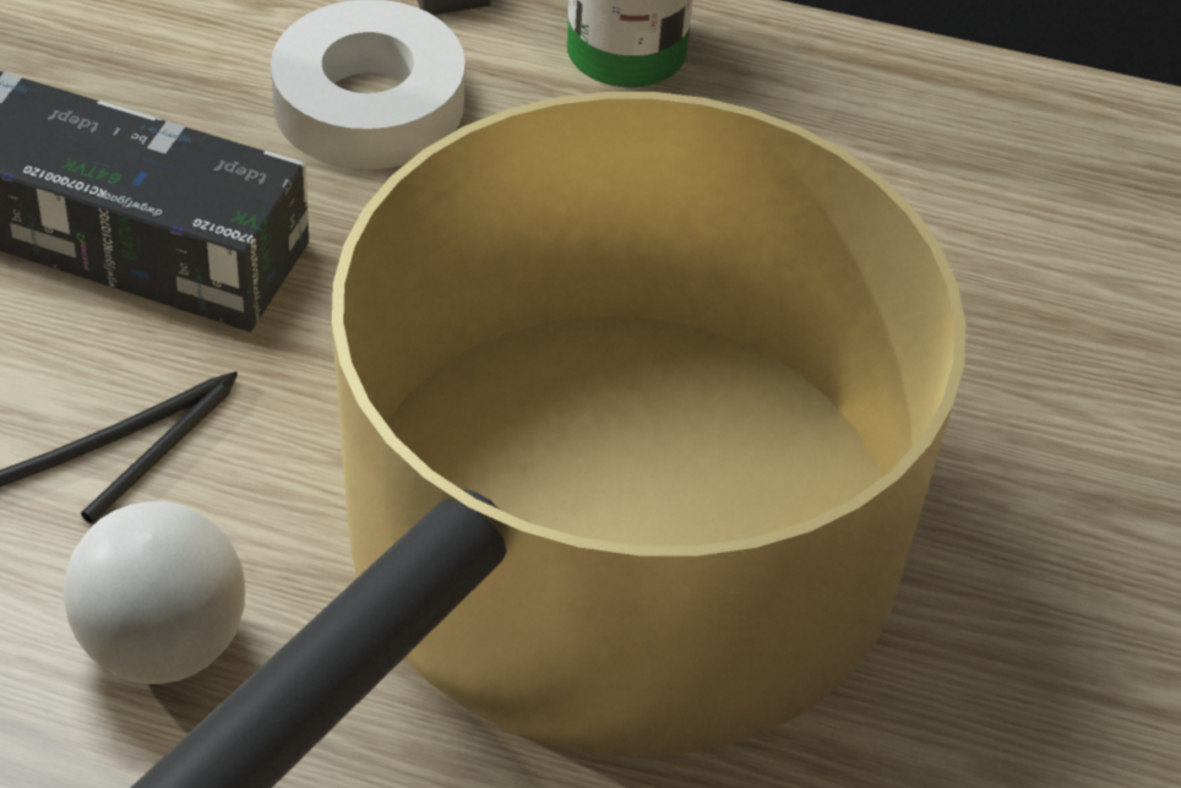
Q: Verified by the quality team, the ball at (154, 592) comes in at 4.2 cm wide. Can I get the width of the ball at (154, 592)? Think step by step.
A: Physical span ≈ 4.2 cm (given)
No estimate is needed, so the answer is 4.2 cm.
